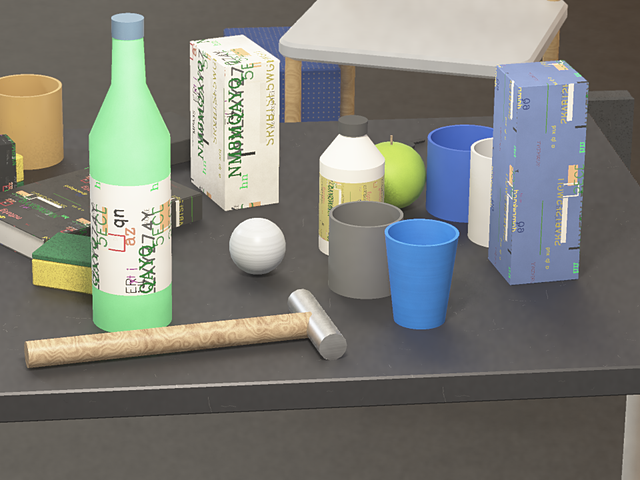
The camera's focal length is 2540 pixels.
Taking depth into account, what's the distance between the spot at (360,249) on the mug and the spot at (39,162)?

~1.7 feet

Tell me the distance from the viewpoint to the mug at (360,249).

~8.1 feet

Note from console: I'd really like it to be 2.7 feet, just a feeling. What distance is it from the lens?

~8.1 feet

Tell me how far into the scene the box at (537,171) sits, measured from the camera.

~8.2 feet

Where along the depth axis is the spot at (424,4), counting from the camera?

~14.9 feet

